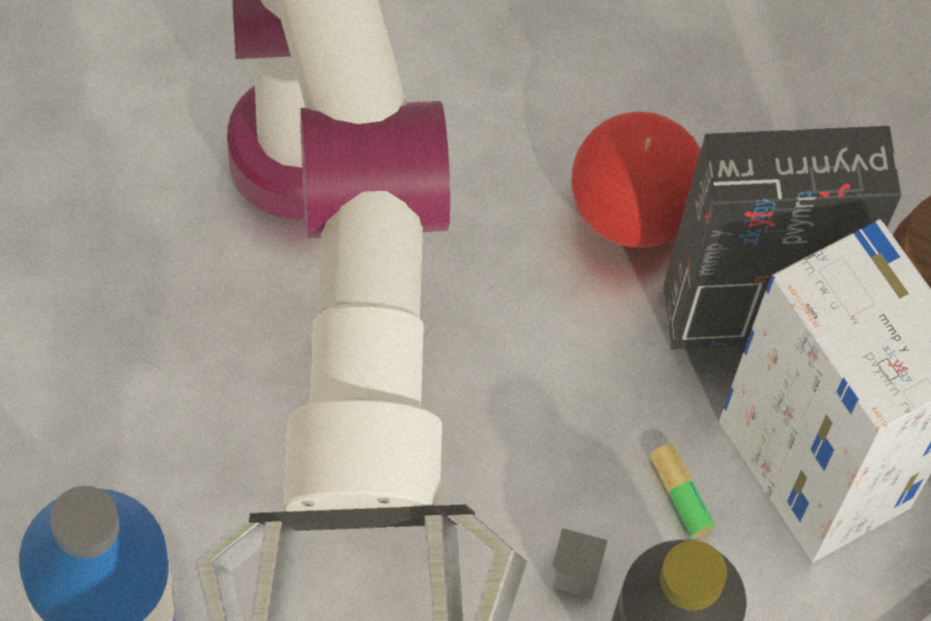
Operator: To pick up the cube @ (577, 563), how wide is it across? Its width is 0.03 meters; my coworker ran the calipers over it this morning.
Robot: 0.03 meters
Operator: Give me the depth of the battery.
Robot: 1.76 meters
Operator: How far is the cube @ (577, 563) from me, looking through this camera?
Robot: 1.72 meters
